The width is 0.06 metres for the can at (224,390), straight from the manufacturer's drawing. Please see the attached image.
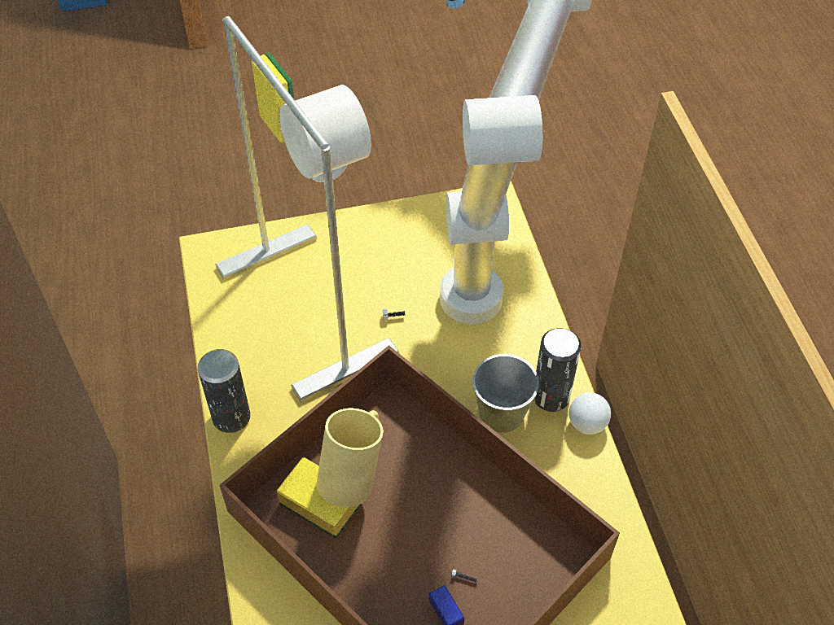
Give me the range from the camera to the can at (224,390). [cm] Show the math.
Physical span ≈ 6.0 cm (your figure)
Endpoints: (205, 395), (243, 386)
Apparent span = sqrt((243 - 205)^2 + (395 - 386)^2) = 39 px
Focal length ≈ 1080 px
Distance = focal length * physical span / apparent span = 1080 * 6.0 / 39 = 166.2 cm
